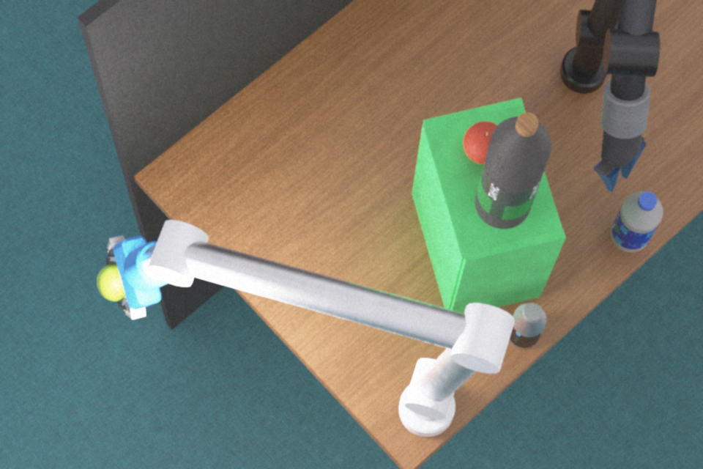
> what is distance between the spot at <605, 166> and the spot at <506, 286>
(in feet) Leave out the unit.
1.2
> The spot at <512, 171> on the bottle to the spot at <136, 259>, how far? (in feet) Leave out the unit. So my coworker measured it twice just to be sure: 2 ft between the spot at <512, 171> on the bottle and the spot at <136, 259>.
2
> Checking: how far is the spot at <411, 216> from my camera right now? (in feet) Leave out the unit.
9.6
